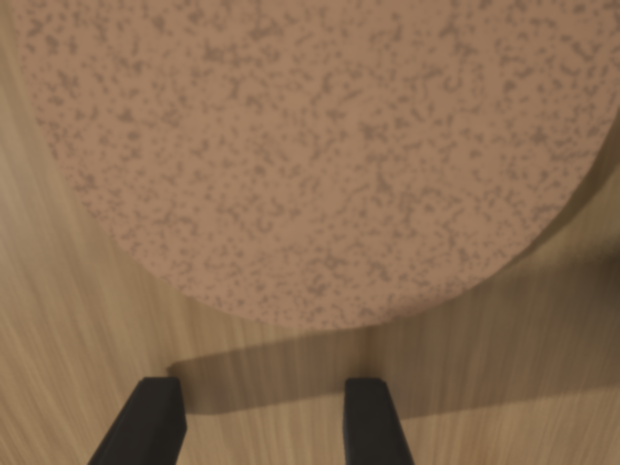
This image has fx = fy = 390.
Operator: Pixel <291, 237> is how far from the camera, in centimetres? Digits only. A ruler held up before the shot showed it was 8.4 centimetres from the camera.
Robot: 8.4
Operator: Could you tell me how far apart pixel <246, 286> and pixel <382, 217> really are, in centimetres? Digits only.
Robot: 3.4
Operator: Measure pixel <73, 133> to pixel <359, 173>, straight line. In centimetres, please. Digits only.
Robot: 5.6
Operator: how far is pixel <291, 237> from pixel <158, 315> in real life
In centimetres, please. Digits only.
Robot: 4.2
